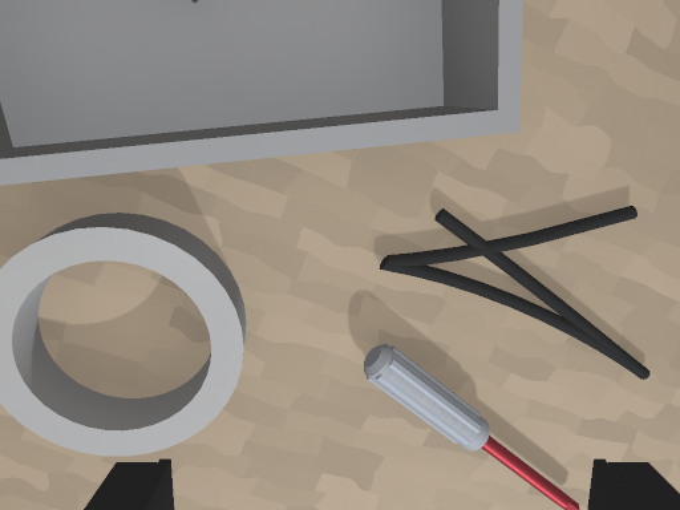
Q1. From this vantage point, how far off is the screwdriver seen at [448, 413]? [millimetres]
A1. Around 242 millimetres

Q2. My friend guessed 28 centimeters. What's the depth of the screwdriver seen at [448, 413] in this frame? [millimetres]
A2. Around 242 millimetres

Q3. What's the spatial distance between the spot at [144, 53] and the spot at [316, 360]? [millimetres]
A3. Around 151 millimetres

